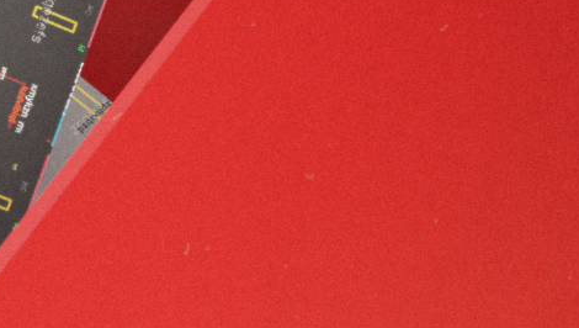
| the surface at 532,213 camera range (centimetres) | 73 |
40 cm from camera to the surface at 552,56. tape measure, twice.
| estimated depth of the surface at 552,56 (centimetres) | 40 |
